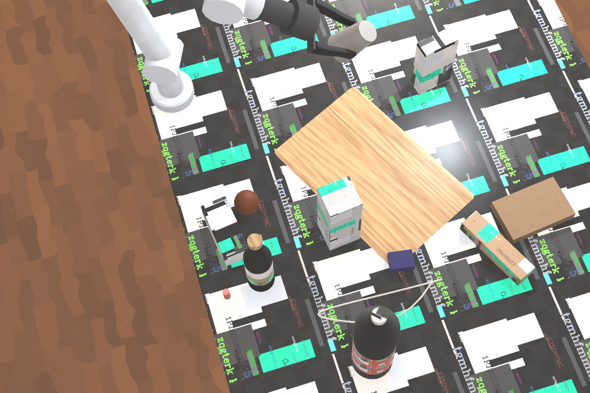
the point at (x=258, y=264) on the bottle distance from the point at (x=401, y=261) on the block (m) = 0.34
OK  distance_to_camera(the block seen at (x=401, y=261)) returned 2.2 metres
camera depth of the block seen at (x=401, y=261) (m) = 2.2
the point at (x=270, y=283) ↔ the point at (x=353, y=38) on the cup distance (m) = 0.57
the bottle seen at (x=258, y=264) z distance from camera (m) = 2.06
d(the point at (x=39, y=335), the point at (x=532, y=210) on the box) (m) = 1.55
